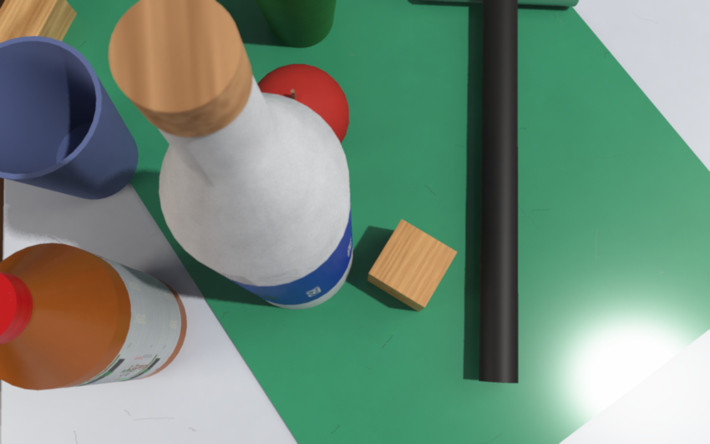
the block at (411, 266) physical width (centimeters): 3.9
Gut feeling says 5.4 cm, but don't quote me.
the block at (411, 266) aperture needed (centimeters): 3.9
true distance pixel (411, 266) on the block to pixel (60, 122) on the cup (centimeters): 25.7
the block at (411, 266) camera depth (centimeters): 40
